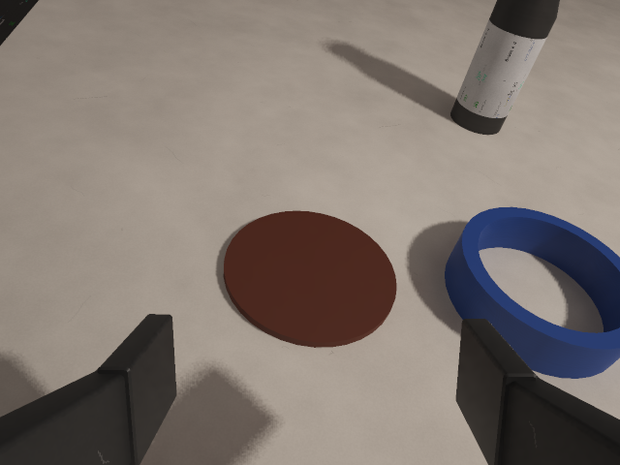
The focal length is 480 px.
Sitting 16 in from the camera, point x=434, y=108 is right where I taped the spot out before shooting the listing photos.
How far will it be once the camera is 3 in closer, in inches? 13 in
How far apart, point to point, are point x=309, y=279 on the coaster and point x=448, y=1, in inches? 23 in
